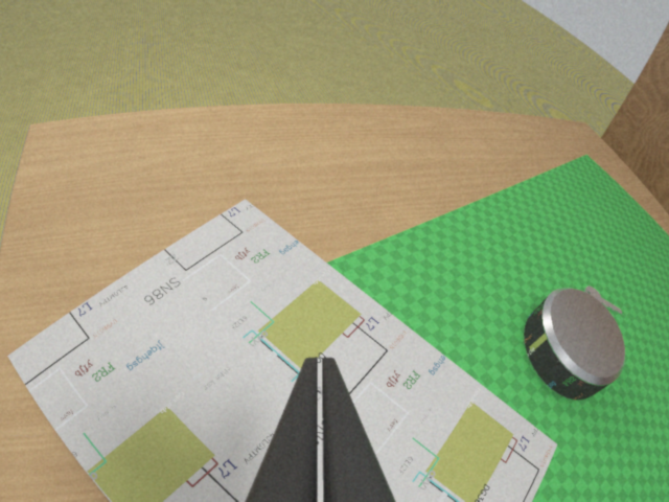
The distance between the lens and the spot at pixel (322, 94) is 173 cm.
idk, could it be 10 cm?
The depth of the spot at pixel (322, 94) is 173 cm.
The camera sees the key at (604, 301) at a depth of 36 cm.
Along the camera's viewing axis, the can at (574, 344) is 27 cm out.
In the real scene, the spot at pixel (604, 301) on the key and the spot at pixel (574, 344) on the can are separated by 12 cm, point to point.
